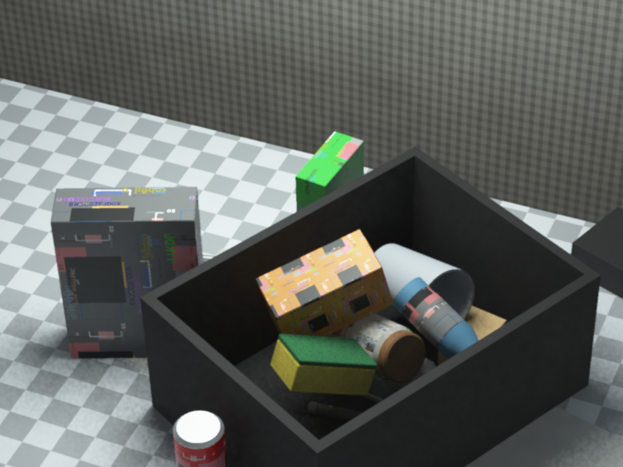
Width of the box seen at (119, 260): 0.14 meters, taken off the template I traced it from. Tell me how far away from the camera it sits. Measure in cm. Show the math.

True size: about 14.0 cm (your figure)
Endpoints: (58, 273), (186, 271)
Size in pixels = sqrt((186 - 58)^2 + (273 - 271)^2) = 128 px
Focal length: about 1860 px
Depth = focal length * true size / size in pixels = 1860 * 14.0 / 128 = 203.4 cm
